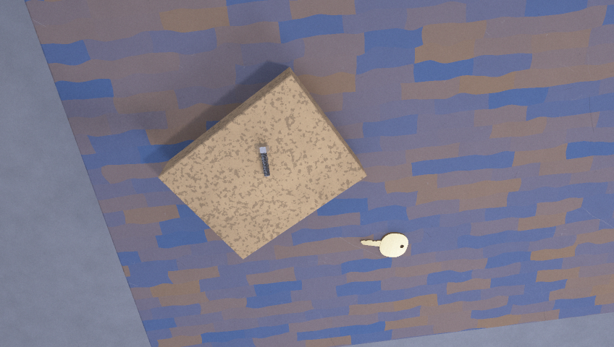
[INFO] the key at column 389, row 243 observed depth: 382 mm
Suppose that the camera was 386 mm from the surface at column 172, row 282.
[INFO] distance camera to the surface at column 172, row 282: 386 mm
